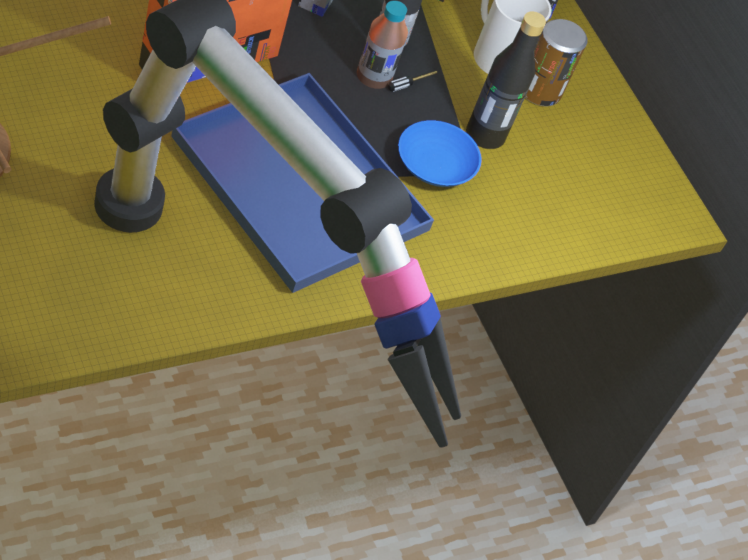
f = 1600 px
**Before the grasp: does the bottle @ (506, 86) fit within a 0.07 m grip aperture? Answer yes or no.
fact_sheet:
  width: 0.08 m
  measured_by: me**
No.

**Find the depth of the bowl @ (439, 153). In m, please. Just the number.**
3.15

